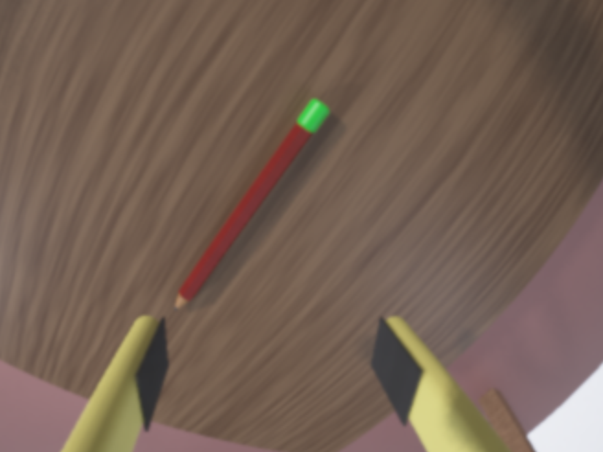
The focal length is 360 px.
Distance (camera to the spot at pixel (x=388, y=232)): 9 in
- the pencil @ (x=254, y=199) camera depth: 7 in
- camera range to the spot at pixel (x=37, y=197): 6 in
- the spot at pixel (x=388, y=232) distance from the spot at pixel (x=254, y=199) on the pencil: 4 in
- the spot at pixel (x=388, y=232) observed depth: 9 in
